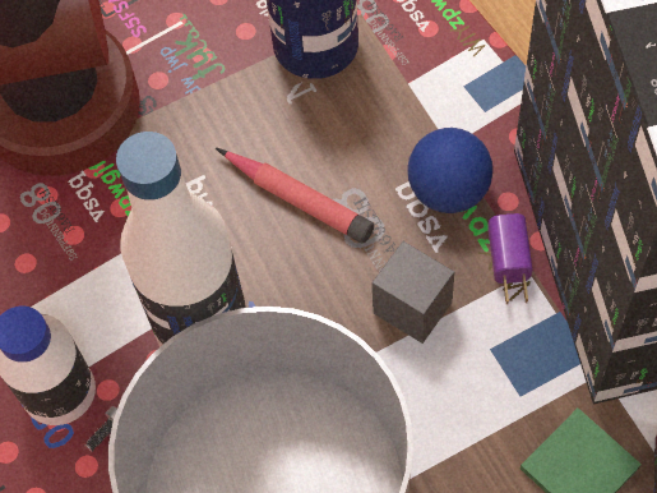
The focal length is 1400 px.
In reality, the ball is 2.2 in wide.
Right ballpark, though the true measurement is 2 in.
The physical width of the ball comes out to 2 in.
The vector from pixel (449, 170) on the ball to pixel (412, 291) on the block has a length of 3.2 in.
